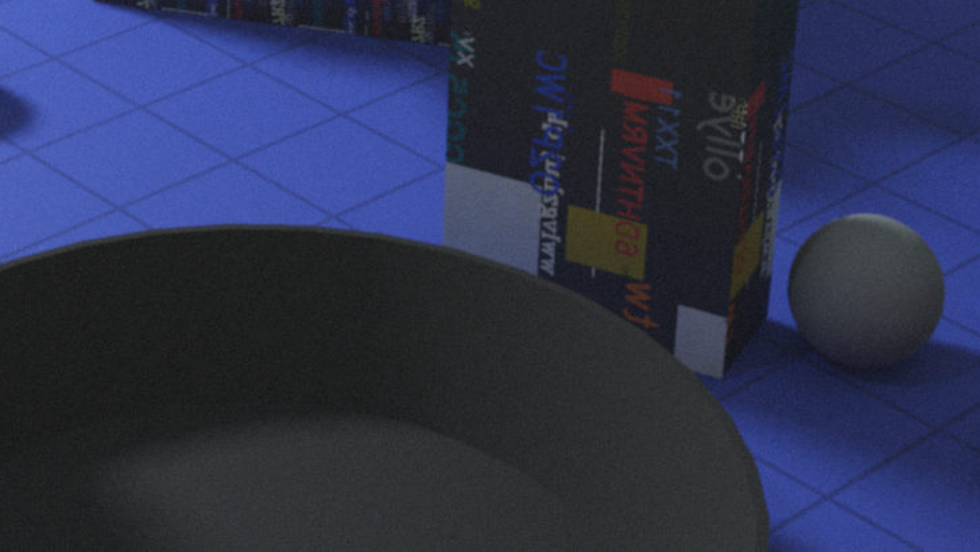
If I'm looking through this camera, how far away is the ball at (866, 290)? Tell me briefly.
Approximately 29.8 in.

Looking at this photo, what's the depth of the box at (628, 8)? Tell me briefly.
About 29.3 in.

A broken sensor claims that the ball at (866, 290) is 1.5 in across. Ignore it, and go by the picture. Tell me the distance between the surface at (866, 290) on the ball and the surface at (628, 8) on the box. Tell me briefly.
Roughly 4 in in a straight line.

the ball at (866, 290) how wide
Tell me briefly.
Looks like 1.6 in.

